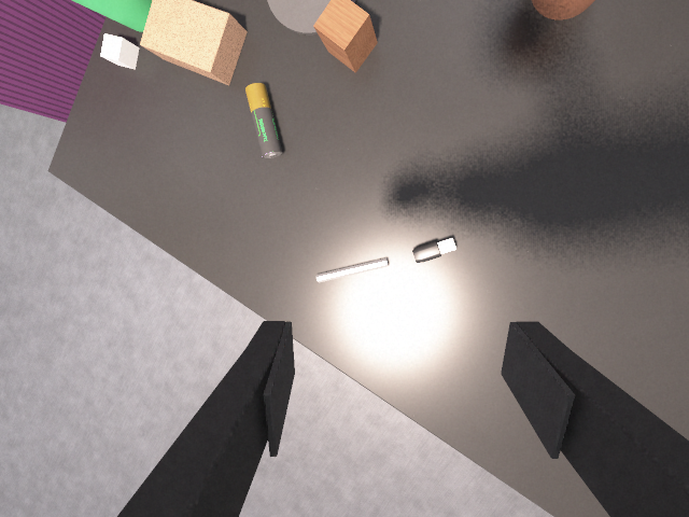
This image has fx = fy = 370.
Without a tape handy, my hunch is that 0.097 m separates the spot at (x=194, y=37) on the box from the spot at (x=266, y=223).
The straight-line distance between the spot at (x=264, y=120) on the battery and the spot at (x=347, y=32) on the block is 0.111 m.
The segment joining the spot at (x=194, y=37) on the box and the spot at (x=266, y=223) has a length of 0.192 m.
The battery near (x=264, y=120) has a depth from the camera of 0.362 m.
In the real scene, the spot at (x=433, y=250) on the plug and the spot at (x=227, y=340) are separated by 1.331 m, point to point.
